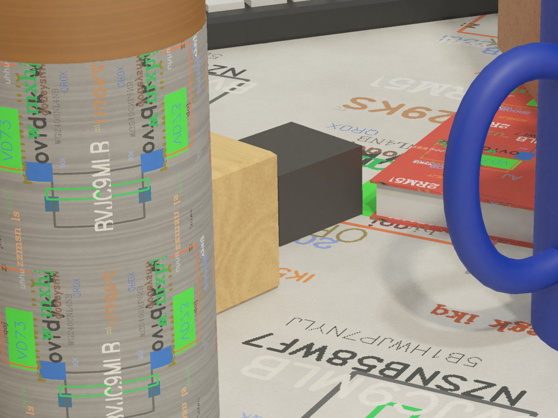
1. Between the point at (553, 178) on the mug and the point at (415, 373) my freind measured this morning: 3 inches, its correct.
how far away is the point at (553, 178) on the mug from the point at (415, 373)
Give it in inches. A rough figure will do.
3 inches
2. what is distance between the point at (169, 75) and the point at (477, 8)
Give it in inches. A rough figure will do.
About 20 inches
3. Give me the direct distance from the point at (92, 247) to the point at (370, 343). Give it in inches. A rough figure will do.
About 6 inches
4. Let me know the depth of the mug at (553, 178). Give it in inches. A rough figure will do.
About 25 inches
